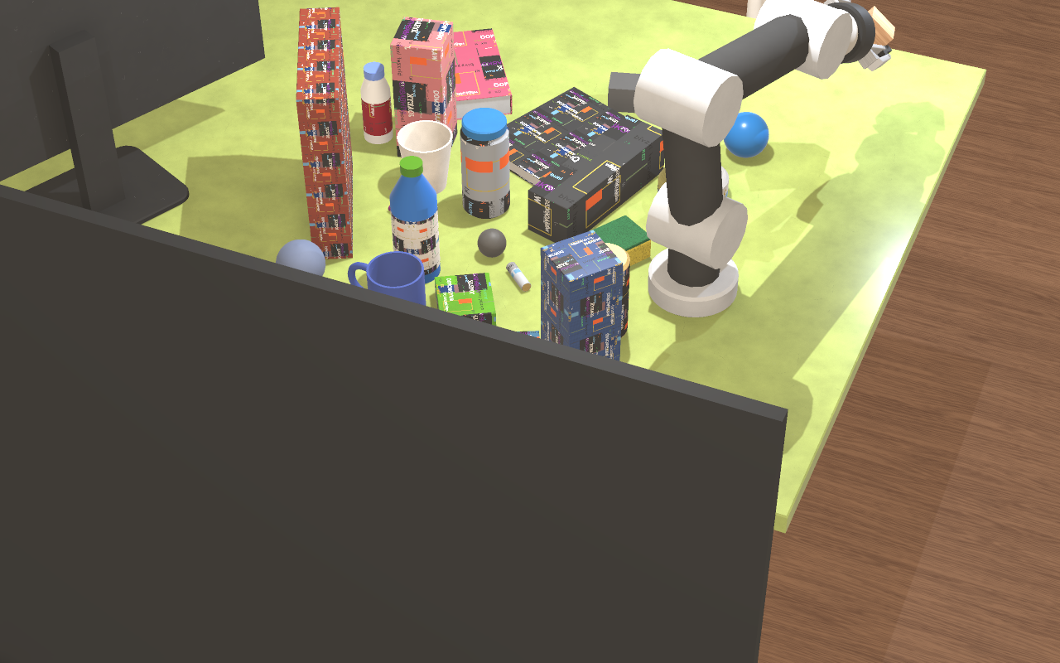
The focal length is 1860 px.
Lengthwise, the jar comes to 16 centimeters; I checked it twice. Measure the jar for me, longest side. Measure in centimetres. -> 16
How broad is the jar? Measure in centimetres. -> 7
